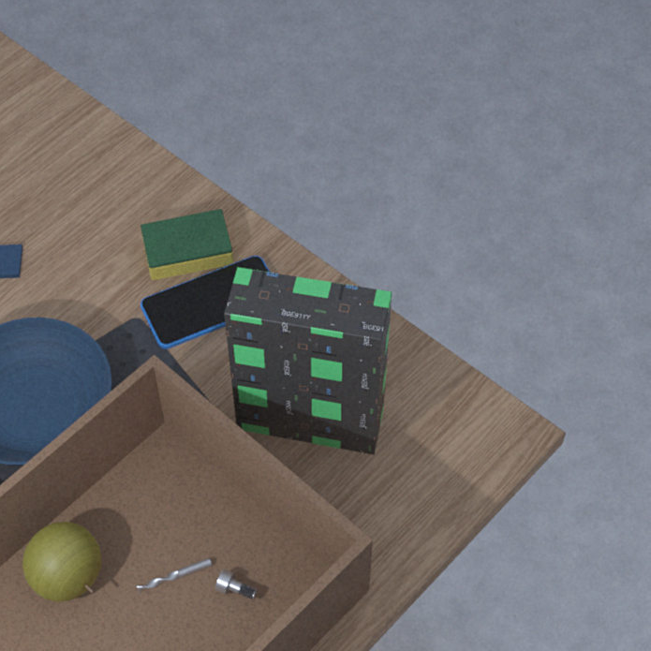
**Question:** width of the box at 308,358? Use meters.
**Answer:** 0.16 metres

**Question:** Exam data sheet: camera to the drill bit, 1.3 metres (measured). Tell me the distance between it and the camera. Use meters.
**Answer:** 1.3 metres

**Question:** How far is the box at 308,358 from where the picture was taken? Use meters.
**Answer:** 1.25 metres

